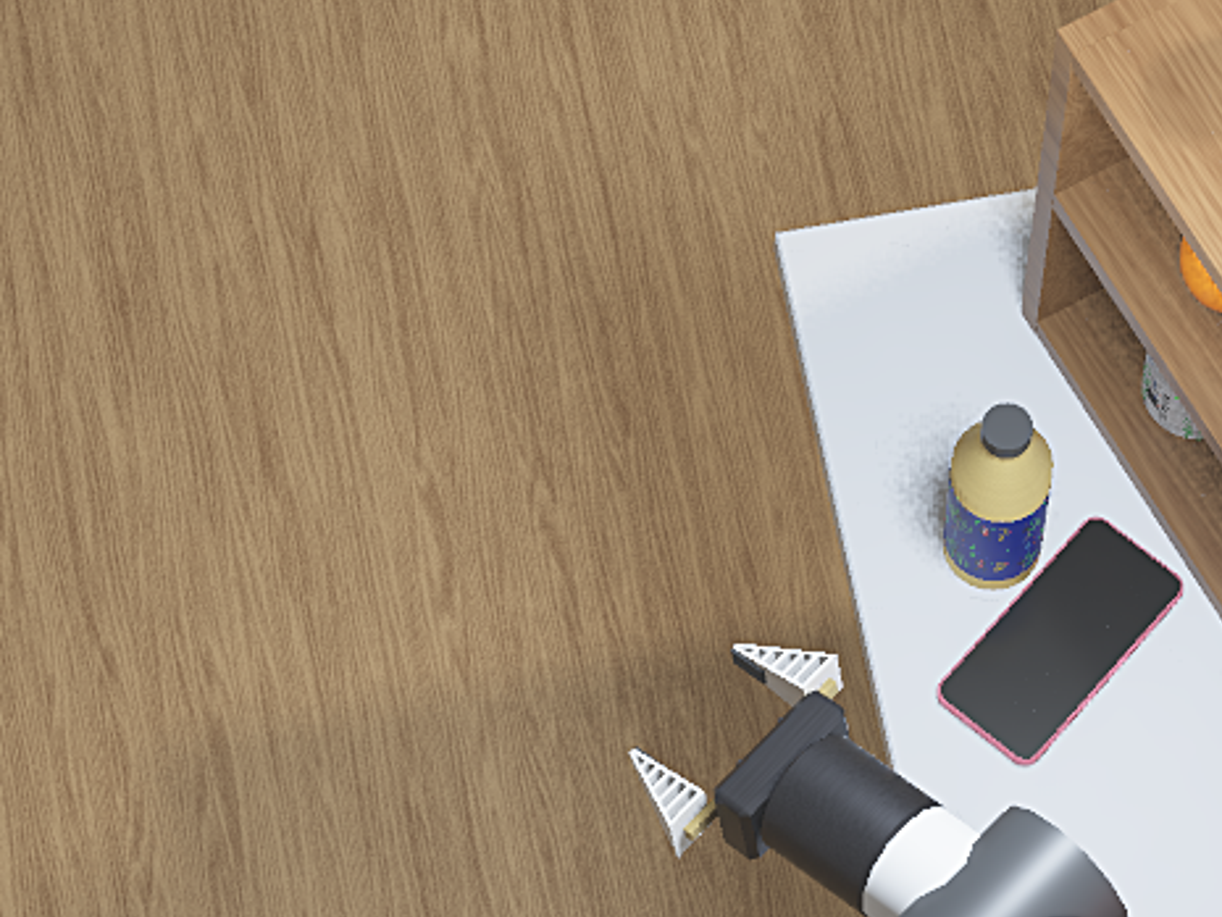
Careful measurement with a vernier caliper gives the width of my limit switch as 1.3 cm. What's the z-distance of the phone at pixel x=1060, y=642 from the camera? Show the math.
Actual size ≈ 7.5 cm
Endpoints: (1015, 600), (1107, 682)
Size in pixels = √((1107 − 1015)² + (682 − 600)²) = 123 px
Focal length ≈ 5520 px
Depth = focal length × actual size ÷ size in pixels = 5520 × 7.5 ÷ 123 = 336.6 cm
